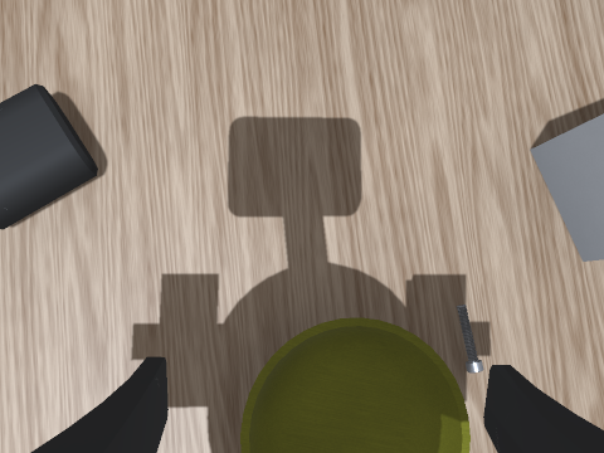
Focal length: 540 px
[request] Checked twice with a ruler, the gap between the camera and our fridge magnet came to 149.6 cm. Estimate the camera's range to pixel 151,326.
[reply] Around 19.9 cm.
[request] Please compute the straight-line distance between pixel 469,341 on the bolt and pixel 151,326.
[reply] Around 12.2 cm.
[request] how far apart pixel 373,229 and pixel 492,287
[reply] Around 5.4 cm.
